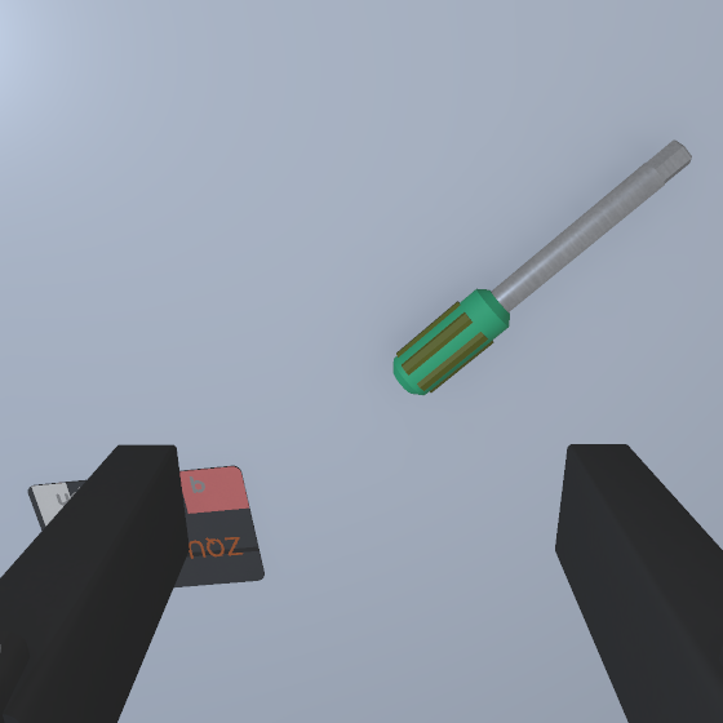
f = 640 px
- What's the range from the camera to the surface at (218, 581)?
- 264 millimetres
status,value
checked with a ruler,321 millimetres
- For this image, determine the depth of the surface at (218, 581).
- 321 millimetres
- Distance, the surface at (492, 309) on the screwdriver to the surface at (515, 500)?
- 103 millimetres
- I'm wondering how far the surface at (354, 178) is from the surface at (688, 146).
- 126 millimetres
